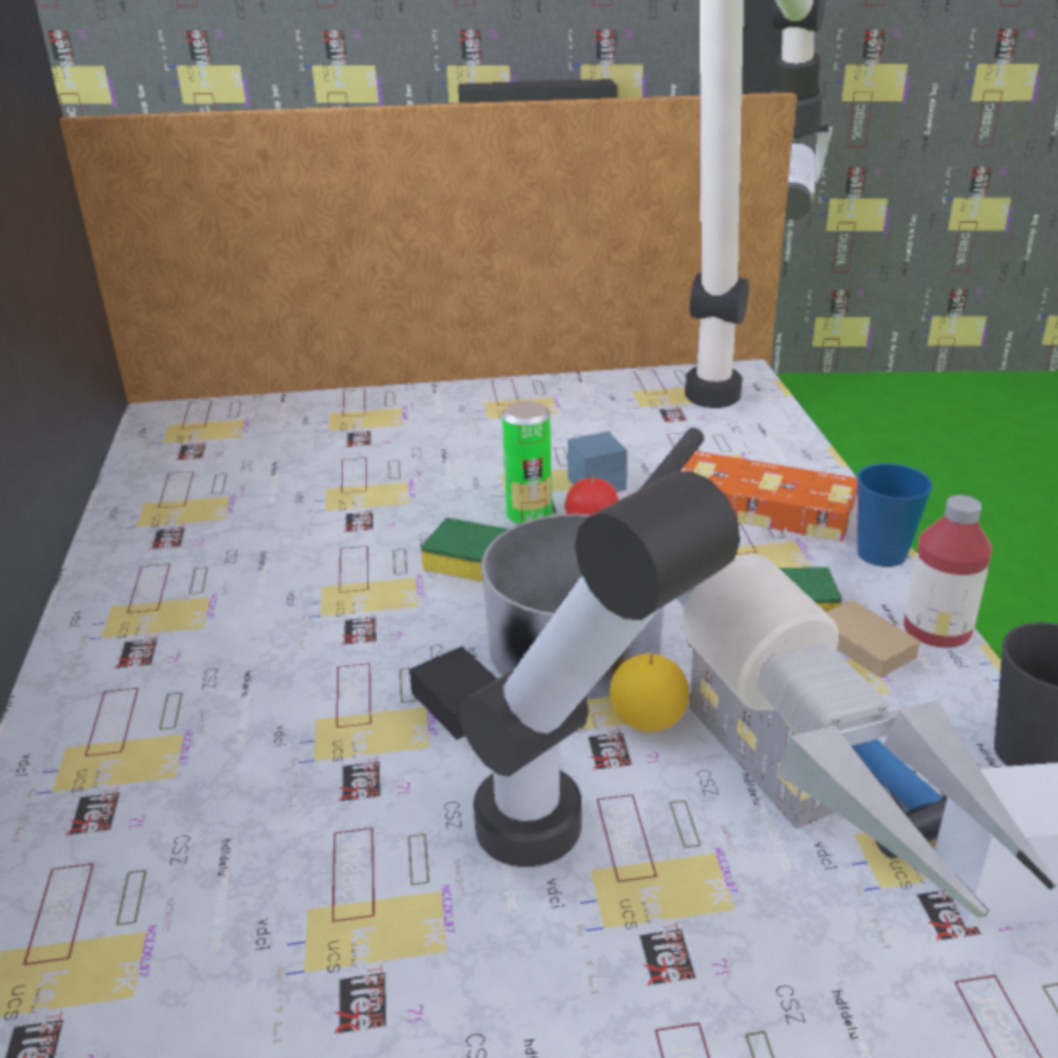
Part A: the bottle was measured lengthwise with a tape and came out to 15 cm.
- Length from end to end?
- 15 cm.
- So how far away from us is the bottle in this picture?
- 101.9 cm.
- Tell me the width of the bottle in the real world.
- 6.4 cm.
